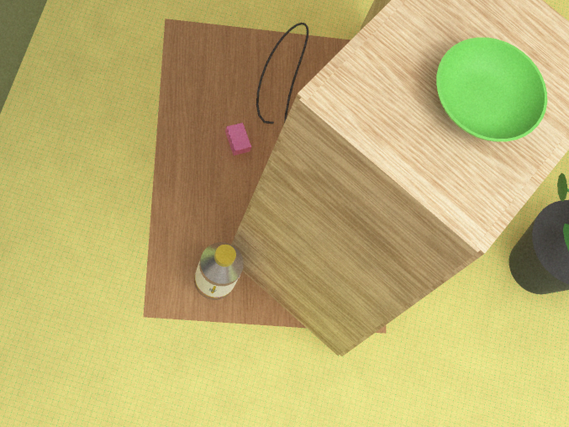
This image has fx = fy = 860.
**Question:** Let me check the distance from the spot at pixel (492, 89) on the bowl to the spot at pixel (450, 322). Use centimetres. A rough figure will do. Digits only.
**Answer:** 59

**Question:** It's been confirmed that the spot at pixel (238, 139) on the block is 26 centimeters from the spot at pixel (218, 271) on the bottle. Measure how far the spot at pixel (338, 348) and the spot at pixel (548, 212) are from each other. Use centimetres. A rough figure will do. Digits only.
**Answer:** 37

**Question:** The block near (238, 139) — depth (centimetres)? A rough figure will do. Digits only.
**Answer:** 133

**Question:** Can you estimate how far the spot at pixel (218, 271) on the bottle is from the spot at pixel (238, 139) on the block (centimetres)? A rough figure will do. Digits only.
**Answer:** 26

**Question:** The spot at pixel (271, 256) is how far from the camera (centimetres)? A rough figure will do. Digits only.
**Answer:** 116

